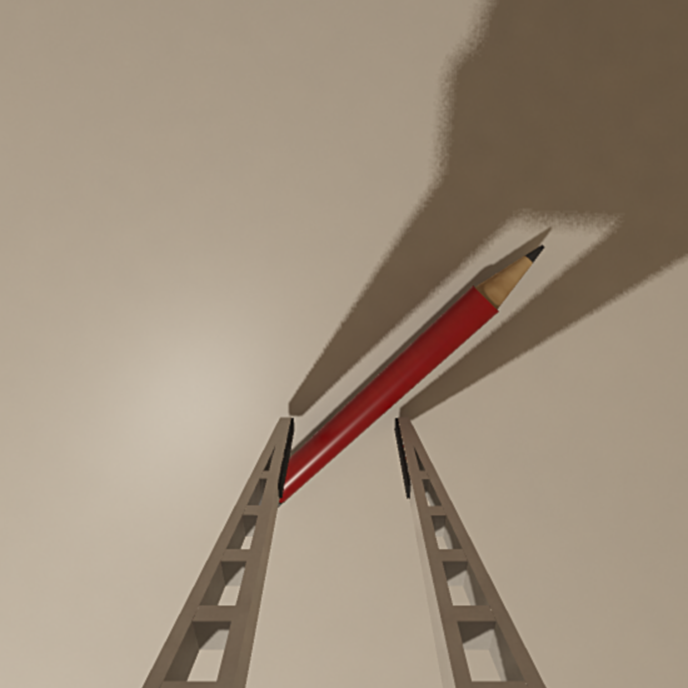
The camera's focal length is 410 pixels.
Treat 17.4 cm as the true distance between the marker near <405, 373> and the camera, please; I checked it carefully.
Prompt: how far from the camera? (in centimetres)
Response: 17.4 cm

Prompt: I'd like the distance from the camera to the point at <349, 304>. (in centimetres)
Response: 17.7 cm

